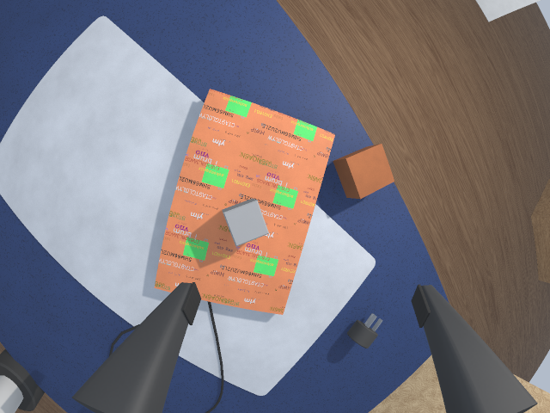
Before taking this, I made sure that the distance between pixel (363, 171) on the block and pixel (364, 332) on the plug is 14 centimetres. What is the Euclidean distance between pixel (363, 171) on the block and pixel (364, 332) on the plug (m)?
No need to estimate: it's 0.14 meters.

